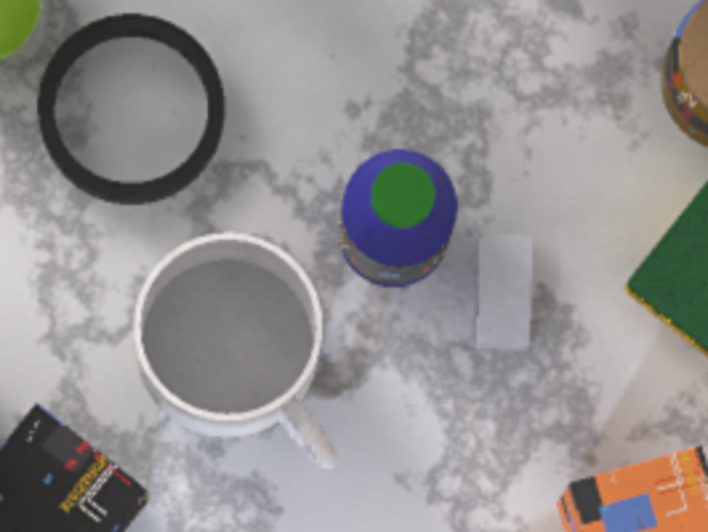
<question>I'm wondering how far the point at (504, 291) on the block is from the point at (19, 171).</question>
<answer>Roughly 0.25 m.</answer>
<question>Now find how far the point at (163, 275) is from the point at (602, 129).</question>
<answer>Roughly 0.24 m.</answer>
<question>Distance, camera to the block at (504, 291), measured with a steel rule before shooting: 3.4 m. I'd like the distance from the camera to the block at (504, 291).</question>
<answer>3.4 m.</answer>
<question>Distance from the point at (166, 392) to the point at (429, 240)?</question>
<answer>Roughly 0.15 m.</answer>
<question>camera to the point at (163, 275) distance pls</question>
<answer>Roughly 3.36 m.</answer>
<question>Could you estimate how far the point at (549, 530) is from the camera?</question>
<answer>Roughly 3.41 m.</answer>
